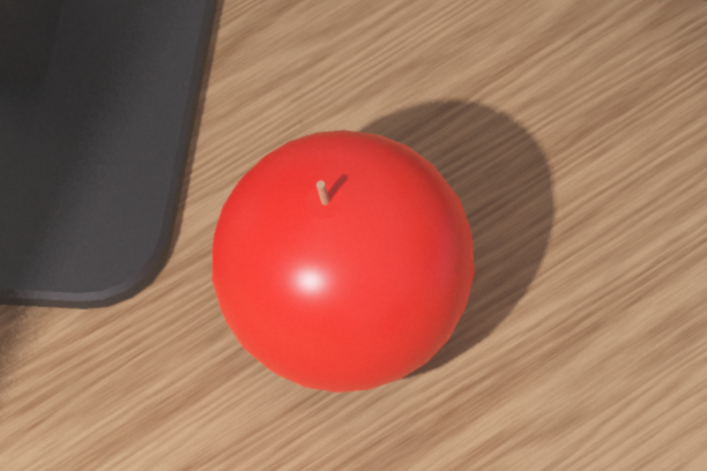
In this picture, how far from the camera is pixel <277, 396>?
685 mm.
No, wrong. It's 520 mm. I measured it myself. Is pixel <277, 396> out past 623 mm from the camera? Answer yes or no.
No.
